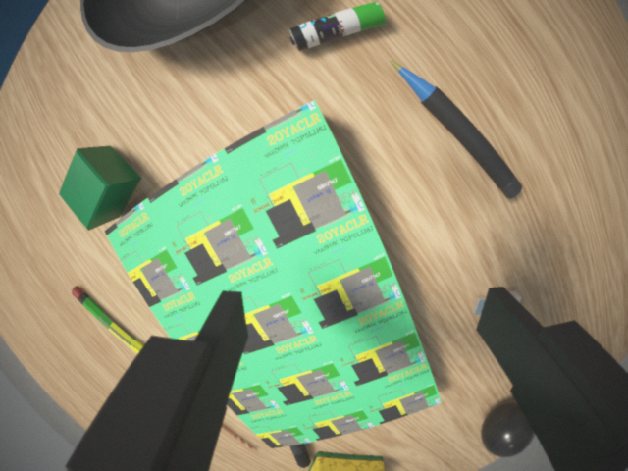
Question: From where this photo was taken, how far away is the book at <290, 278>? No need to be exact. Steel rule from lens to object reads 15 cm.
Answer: 15 cm

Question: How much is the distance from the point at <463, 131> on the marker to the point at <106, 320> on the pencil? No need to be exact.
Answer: 29 cm

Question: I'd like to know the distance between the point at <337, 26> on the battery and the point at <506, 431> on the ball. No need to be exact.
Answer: 32 cm

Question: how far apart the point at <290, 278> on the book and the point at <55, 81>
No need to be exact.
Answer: 24 cm

